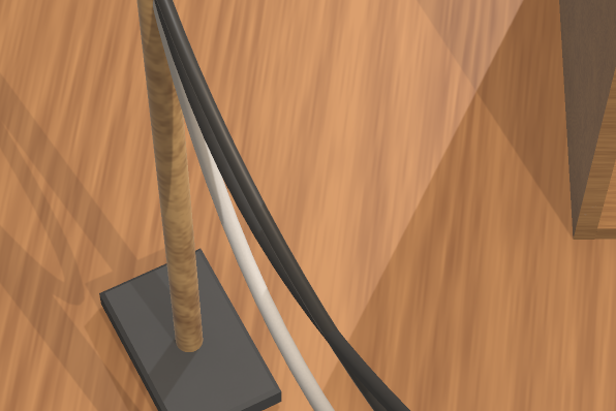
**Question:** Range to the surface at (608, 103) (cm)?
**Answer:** Roughly 90 cm

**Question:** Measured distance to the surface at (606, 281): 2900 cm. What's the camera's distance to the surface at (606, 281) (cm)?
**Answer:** 2900 cm can't be right. It looks like about 99 cm.

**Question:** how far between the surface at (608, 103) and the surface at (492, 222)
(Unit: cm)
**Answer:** Roughly 13 cm

